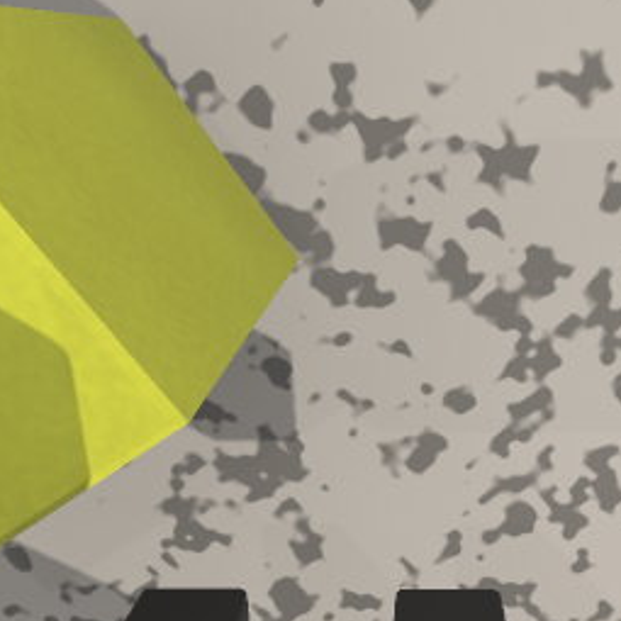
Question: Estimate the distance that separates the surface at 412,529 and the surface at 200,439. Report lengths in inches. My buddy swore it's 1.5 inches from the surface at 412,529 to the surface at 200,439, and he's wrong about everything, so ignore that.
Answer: 1.1 inches.

